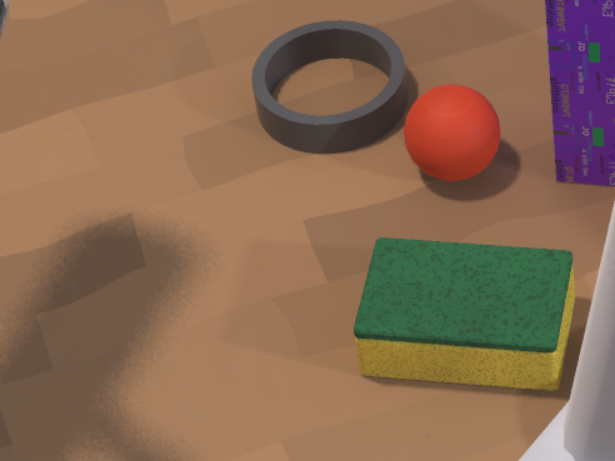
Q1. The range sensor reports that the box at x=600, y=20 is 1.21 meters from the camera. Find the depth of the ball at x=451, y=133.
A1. The camera is 1.27 meters from the ball at x=451, y=133.

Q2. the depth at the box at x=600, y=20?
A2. The camera is 1.21 meters from the box at x=600, y=20.

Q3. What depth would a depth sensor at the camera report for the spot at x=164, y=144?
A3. The camera is 1.35 meters from the spot at x=164, y=144.

